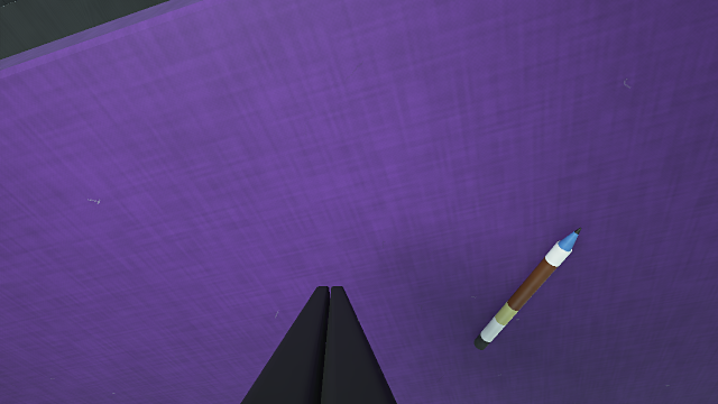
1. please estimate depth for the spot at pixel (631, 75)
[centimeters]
It's about 14 centimeters away.
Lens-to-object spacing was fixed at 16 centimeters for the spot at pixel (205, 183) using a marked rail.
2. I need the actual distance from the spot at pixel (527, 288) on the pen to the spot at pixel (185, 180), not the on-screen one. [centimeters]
It comes to 17 centimeters.
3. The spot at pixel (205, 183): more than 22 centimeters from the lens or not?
no
